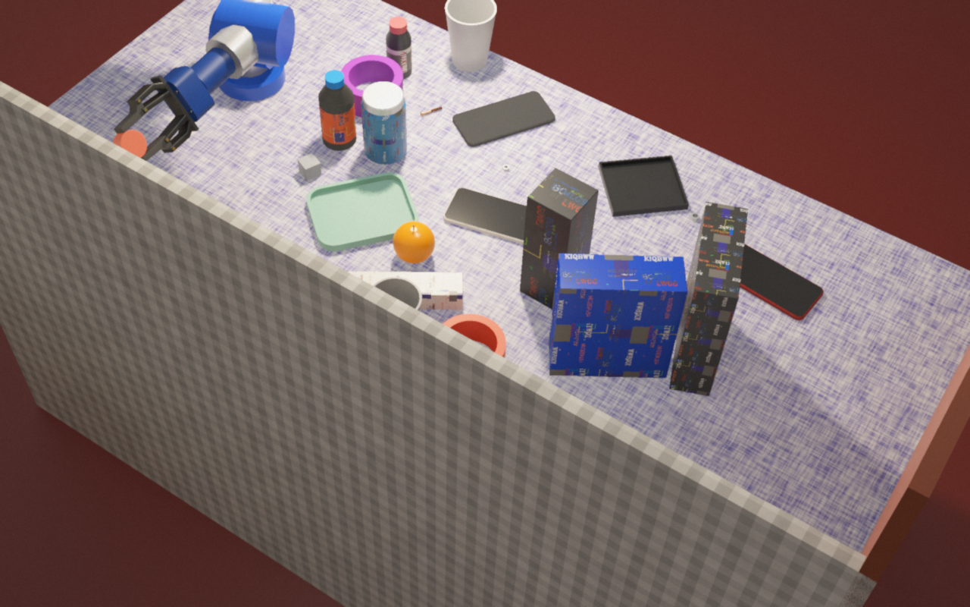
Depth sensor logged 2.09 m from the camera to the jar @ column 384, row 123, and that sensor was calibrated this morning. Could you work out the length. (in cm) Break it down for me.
Depth = 209.0 cm (from the question)
Edge pixels: (382, 82), (385, 164)
Apparent size = √((385 − 382)² + (164 − 82)²) = 82 px
Focal length ≈ 1270 px
True size = depth × apparent size ÷ focal length = 209.0 × 82 ÷ 1270 = 13.5 cm
